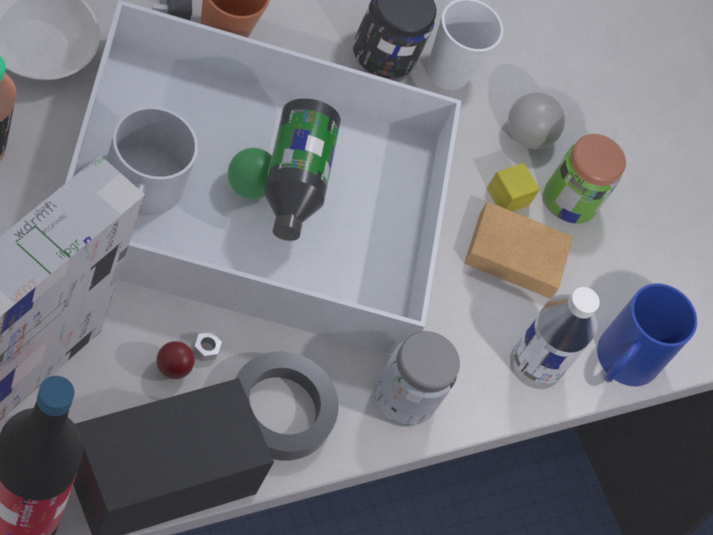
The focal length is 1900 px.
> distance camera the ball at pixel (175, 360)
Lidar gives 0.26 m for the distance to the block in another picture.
Around 1.94 m.
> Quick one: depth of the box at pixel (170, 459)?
Around 1.83 m.
